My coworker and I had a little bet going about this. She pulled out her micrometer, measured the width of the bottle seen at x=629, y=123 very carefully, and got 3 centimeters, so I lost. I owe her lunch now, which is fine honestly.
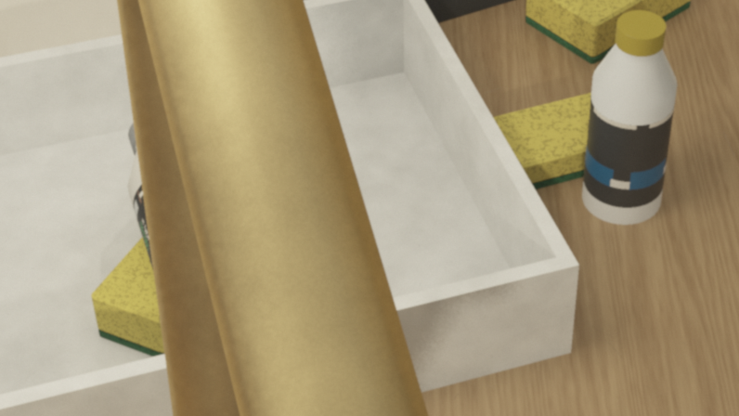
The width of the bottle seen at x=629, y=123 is 3 centimeters.
